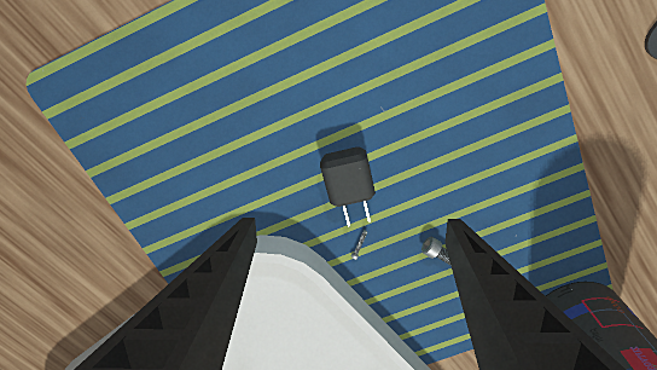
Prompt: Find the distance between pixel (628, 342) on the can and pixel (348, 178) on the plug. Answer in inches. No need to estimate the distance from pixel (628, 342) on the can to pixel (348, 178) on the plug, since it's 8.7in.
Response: 8.7in.

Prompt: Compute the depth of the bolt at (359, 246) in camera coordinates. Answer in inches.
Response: 14.1in.

